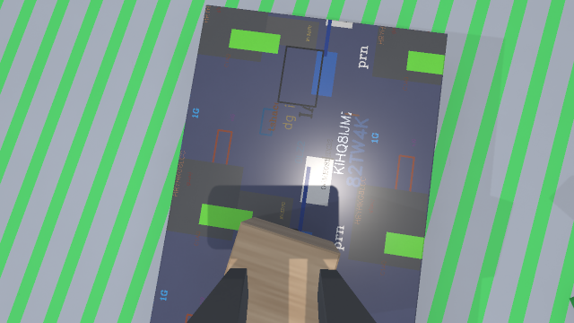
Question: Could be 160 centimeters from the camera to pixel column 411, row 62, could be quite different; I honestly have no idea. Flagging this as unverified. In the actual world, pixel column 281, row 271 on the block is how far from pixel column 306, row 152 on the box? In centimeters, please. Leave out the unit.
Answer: 7

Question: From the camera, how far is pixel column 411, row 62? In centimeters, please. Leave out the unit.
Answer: 21

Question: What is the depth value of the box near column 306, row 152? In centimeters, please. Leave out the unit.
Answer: 20

